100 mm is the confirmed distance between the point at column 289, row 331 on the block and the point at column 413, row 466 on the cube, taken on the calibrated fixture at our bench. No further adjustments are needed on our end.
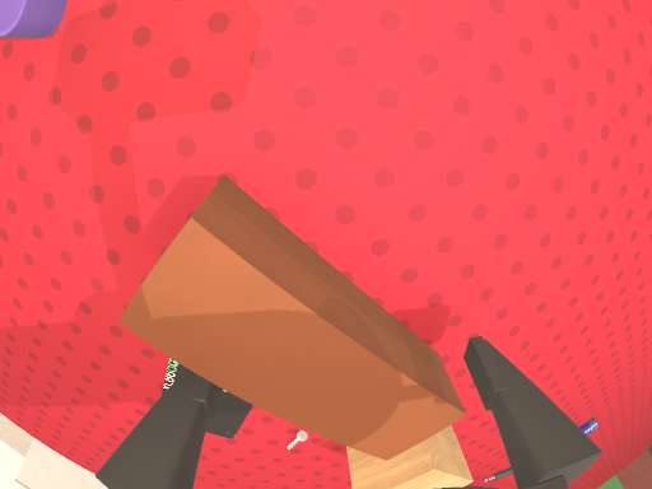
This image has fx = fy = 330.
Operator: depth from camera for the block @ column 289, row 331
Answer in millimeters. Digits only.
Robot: 82
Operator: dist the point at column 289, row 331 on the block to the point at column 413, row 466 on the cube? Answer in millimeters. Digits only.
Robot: 100
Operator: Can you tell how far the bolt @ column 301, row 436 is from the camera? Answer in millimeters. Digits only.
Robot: 157
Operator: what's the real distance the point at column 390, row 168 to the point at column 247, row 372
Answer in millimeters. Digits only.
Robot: 75
